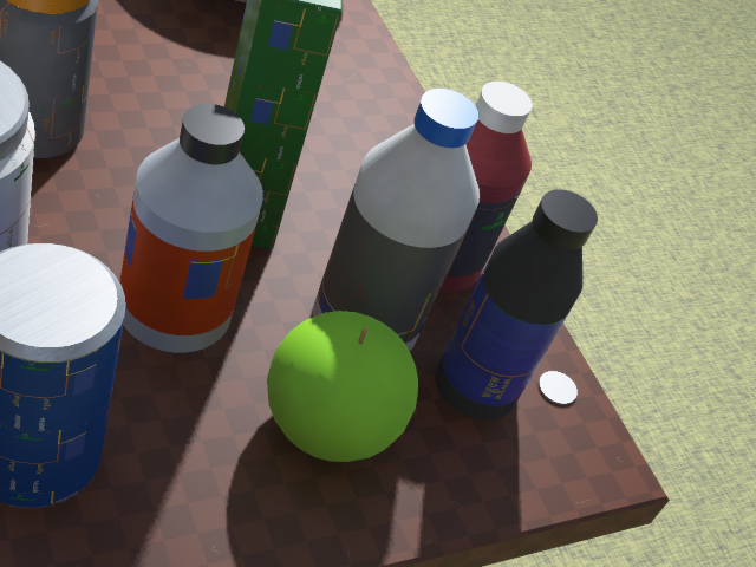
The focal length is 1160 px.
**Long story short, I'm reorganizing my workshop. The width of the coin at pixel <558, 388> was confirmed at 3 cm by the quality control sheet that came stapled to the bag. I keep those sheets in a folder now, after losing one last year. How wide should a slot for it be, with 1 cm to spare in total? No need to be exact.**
4 cm

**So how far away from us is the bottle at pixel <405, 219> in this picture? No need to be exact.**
Approximately 77 cm

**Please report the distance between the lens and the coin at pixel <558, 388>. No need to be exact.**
Approximately 90 cm

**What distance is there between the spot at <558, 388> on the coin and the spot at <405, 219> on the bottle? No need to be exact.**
Approximately 22 cm

